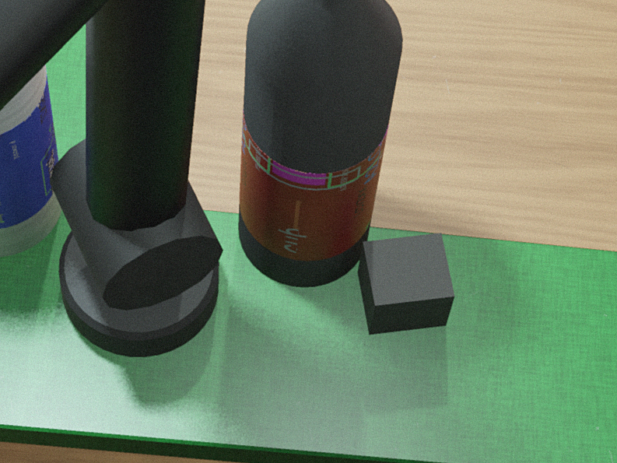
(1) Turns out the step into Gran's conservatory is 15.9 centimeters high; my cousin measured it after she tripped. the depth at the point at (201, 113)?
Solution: Around 125.8 centimeters
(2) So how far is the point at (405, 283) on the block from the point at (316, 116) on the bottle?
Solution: Around 18.8 centimeters
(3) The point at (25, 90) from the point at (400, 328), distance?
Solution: Around 30.2 centimeters
